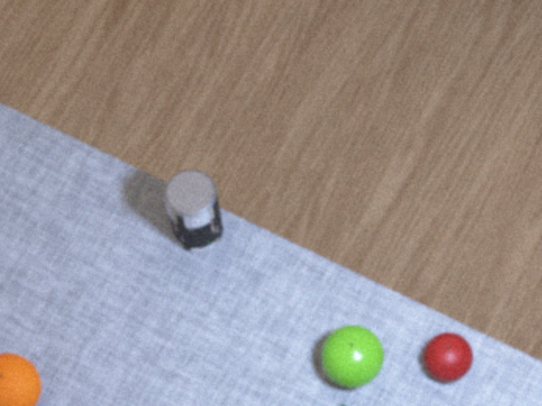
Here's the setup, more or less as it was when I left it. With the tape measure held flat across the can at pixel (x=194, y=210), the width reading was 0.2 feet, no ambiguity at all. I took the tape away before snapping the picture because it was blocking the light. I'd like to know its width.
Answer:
0.2 feet
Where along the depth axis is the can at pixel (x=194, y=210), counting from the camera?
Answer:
about 8.3 feet
